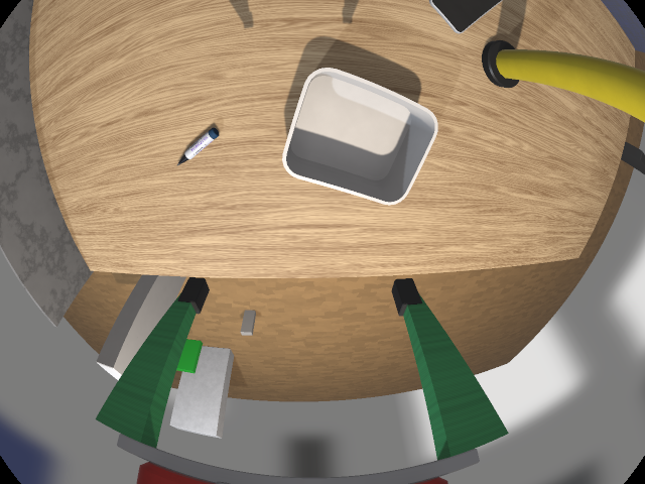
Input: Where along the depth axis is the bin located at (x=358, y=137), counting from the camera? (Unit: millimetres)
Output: I'd estimate 350 mm.
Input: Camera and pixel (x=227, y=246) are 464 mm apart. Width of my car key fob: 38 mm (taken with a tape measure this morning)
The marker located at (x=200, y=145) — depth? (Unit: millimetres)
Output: Depth: 325 mm.
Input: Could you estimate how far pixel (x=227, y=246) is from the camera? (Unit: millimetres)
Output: It's 464 mm away.
